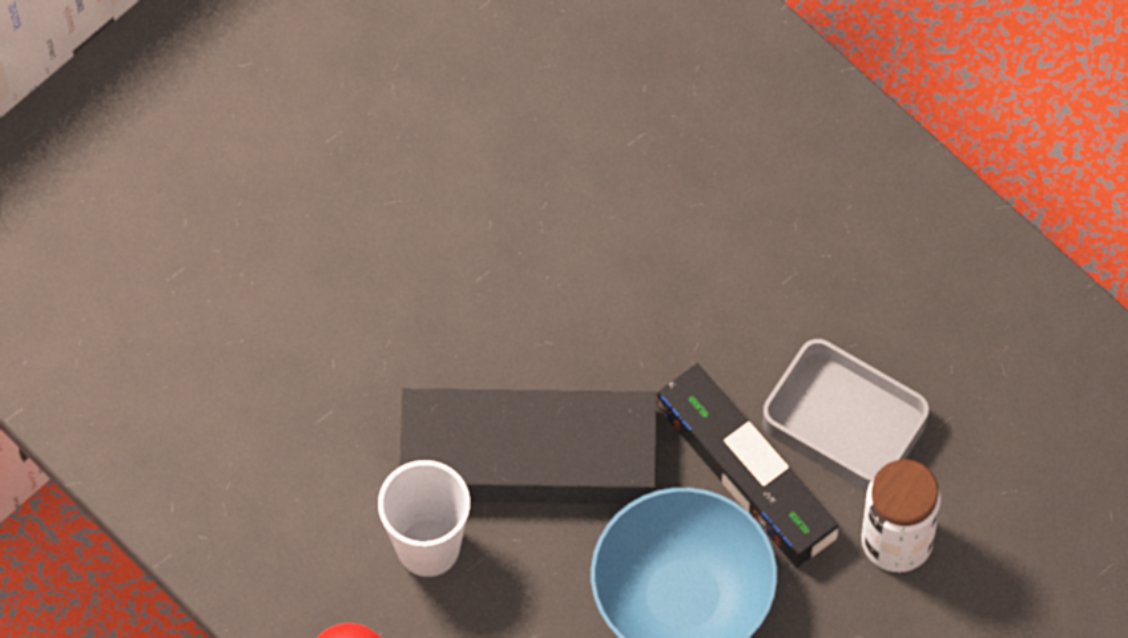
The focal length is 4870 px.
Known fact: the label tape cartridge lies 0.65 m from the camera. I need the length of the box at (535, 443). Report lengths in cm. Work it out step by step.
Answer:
Distance from the camera: about 426.7 cm
Edge pixels: (401, 444), (655, 448)
Span in the image = sqrt((655 - 401)^2 + (448 - 444)^2) = 254 px
Real span = distance from the camera * span in the image / focal length = 426.7 * 254 / 4870 = 22.3 cm
